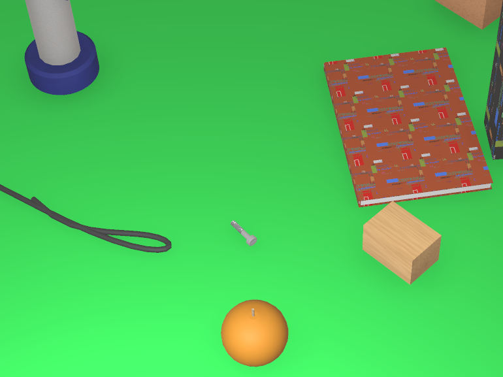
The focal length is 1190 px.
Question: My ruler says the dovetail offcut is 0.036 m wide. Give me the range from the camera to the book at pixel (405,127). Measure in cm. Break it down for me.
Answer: Physical span ~ 15.4 cm
Edge pixels: (342, 142), (468, 110)
Apparent span = sqrt((468 - 342)**2 + (142 - 110)**2) = 130 px
Distance from the camera = focal length * physical span / apparent span = 1190 * 15.4 / 130 = 141.0 cm
